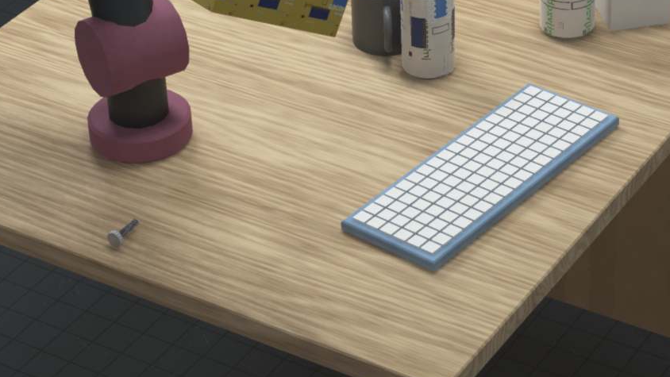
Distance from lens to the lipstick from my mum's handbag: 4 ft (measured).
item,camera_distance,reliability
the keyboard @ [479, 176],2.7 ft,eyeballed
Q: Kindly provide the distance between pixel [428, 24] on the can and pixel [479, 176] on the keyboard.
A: 0.8 ft
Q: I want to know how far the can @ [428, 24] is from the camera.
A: 8.6 ft
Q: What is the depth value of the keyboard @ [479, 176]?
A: 8.1 ft
